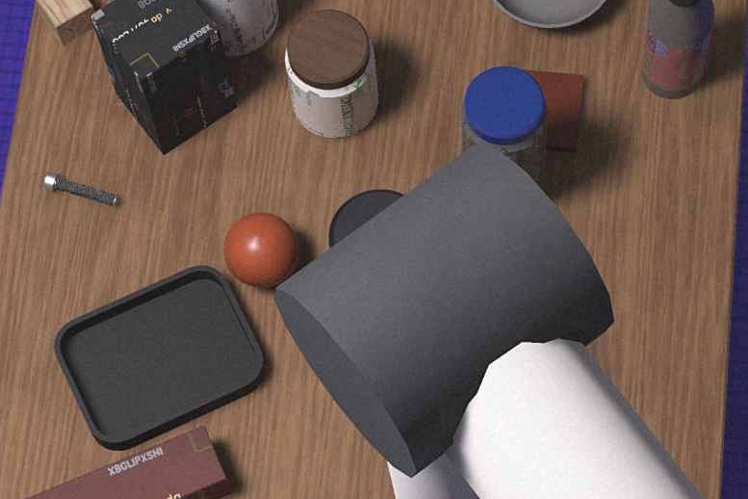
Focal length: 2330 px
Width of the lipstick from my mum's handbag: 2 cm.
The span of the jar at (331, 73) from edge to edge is 7 cm.
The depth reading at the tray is 175 cm.
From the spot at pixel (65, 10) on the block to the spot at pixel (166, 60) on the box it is 16 cm.
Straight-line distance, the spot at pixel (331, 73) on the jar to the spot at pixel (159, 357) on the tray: 25 cm.
